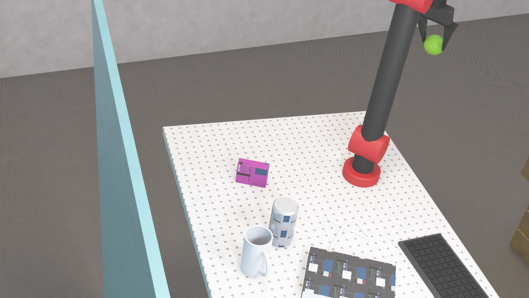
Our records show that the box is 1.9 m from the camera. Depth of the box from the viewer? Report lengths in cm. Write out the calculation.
Depth ≈ 190.0 cm, as given
There's nothing to calculate: the depth is 190.0 cm.
